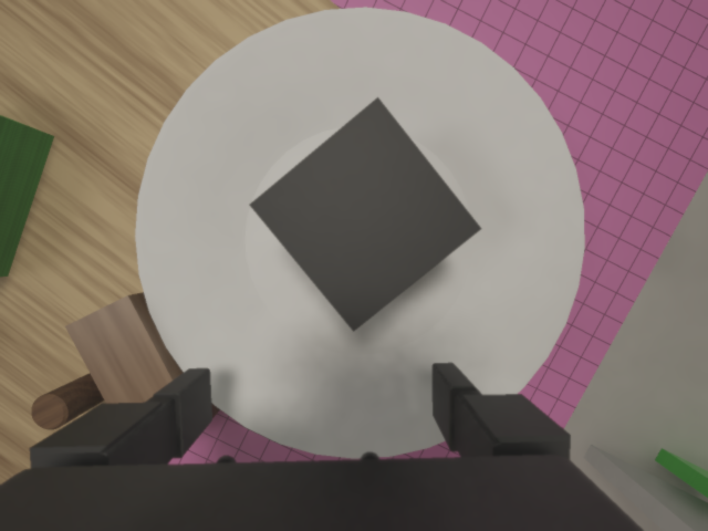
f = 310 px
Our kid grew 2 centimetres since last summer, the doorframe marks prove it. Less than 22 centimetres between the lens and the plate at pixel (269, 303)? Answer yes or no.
Yes.
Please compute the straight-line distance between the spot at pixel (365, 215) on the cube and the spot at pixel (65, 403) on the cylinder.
A string stretched from the spot at pixel (365, 215) on the cube to the spot at pixel (65, 403) on the cylinder would measure 16.5 centimetres.
